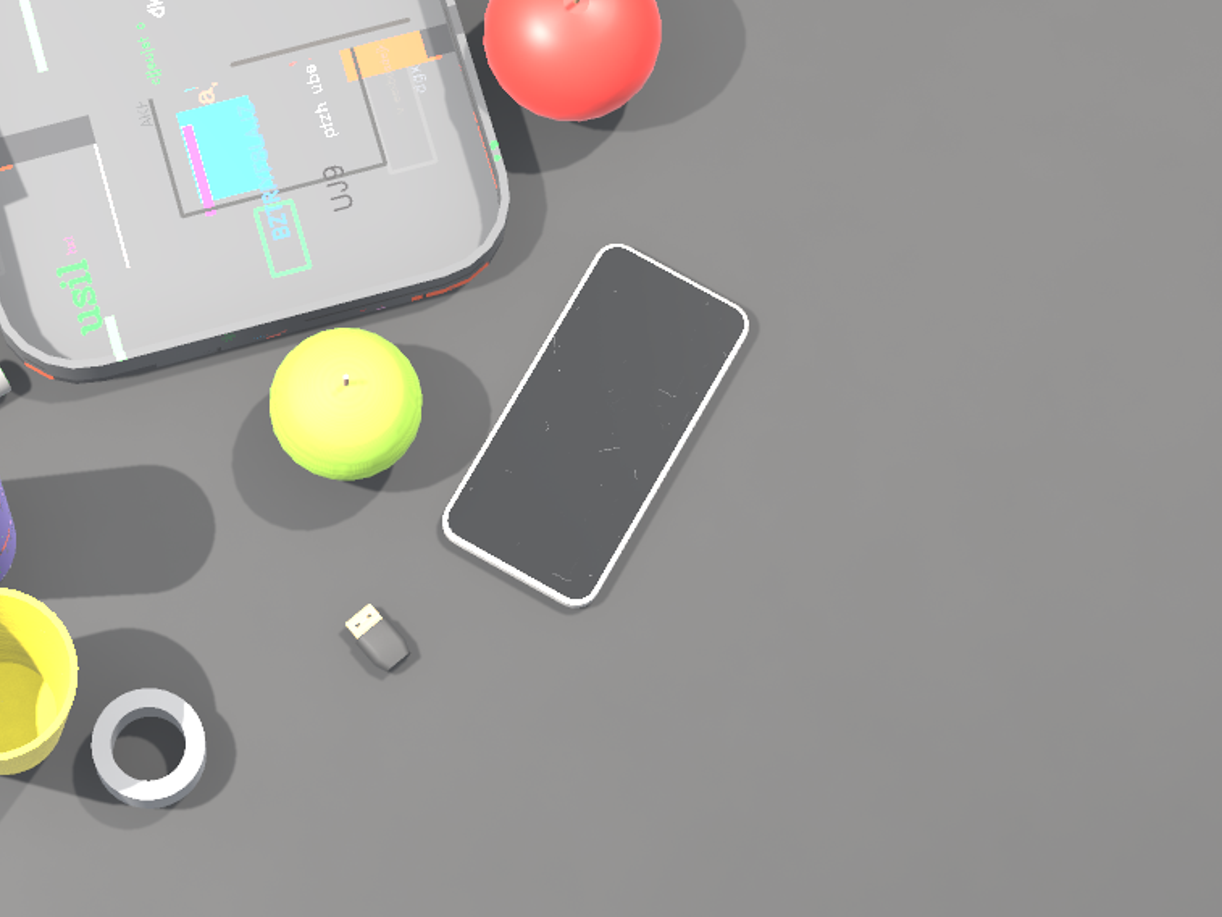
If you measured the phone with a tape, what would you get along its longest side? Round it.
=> 15 centimeters
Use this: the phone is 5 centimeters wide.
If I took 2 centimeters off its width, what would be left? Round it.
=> 3 centimeters
